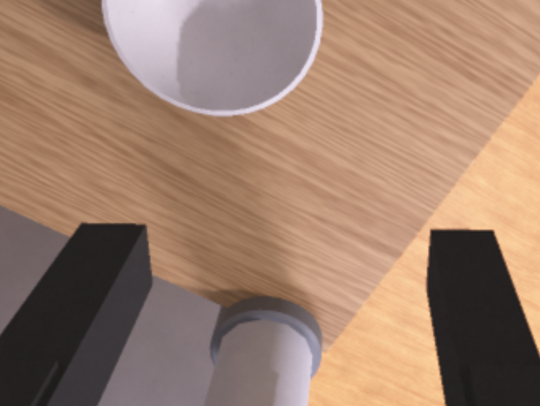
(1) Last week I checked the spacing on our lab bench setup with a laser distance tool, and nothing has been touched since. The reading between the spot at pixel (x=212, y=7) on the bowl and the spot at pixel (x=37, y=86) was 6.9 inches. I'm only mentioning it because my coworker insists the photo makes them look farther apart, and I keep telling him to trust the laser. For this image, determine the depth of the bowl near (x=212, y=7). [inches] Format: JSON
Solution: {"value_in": 22.5}
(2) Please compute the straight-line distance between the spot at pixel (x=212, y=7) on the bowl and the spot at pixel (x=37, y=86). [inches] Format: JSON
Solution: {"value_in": 6.9}
